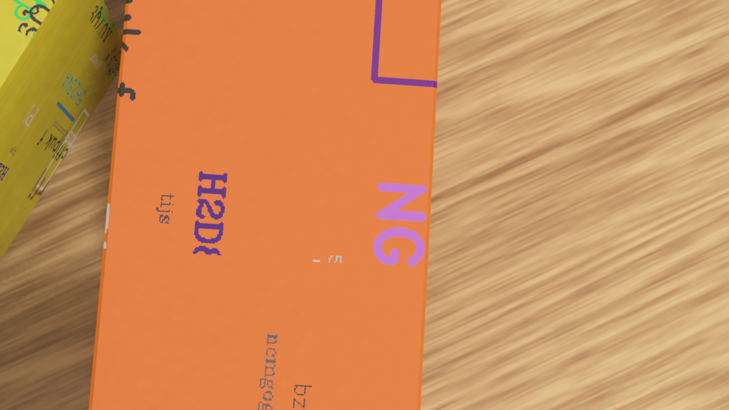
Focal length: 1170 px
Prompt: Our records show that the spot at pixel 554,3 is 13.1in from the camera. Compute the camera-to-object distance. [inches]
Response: That's 13.1in.

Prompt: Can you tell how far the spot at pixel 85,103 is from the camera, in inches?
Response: The depth is 12.2in.

